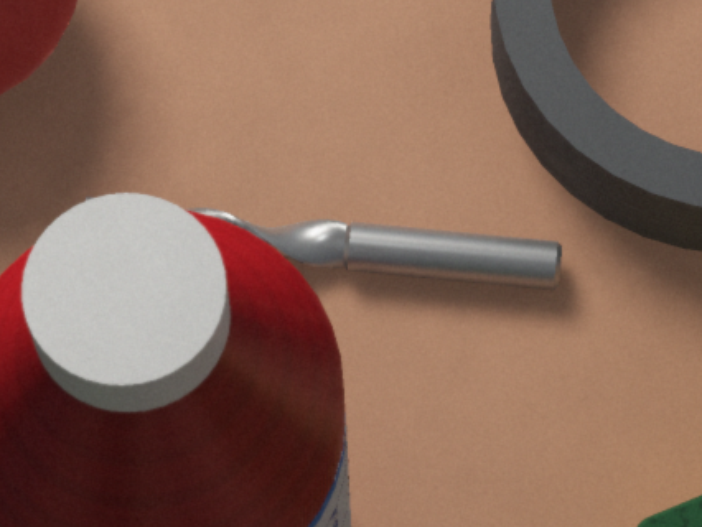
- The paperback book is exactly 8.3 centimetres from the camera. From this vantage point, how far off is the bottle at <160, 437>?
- I'd estimate 48.4 centimetres.
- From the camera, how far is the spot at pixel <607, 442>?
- Maybe 62.5 centimetres.
